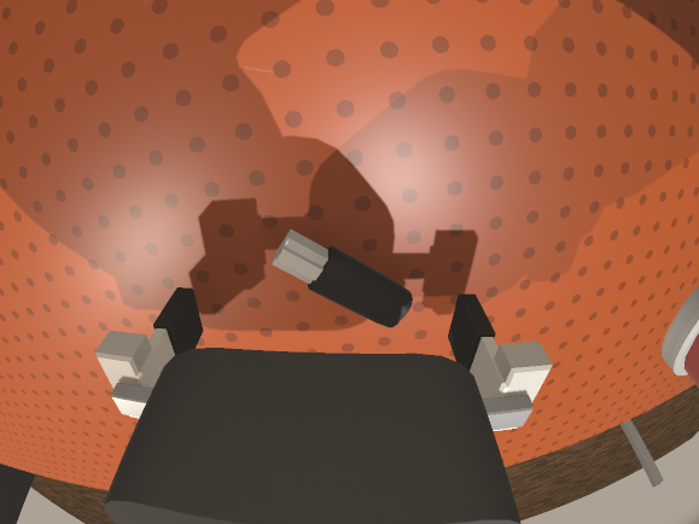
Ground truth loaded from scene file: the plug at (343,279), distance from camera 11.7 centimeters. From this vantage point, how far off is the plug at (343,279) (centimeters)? 11.7 centimeters.
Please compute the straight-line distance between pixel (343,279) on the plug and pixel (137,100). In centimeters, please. About 9.1 centimeters.
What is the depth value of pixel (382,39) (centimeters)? About 9 centimeters.
